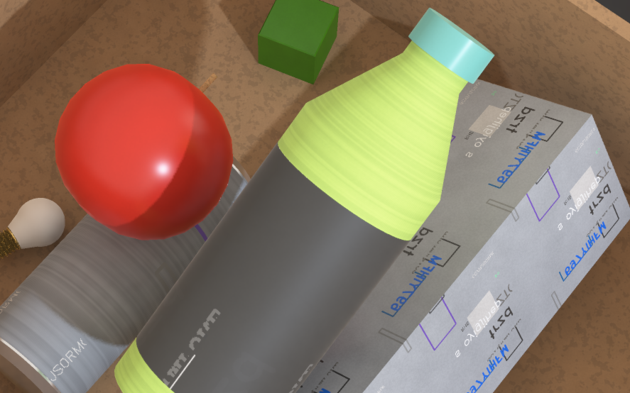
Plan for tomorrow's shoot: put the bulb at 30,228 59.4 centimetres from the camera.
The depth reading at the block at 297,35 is 77.8 centimetres.
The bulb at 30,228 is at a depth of 74.4 centimetres.
